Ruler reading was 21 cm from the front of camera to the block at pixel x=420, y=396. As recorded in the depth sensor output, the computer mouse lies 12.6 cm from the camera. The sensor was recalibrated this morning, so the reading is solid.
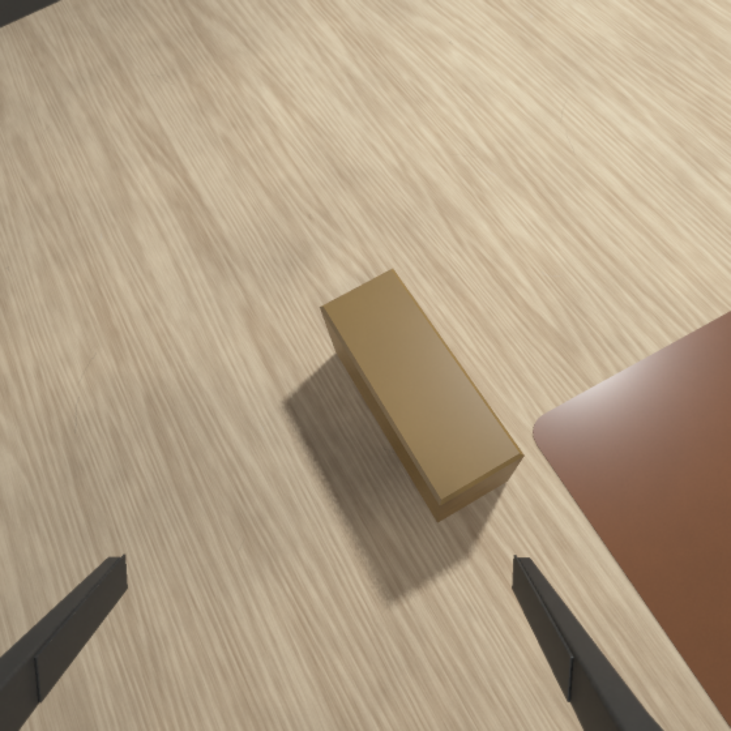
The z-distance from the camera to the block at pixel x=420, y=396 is 21 cm.
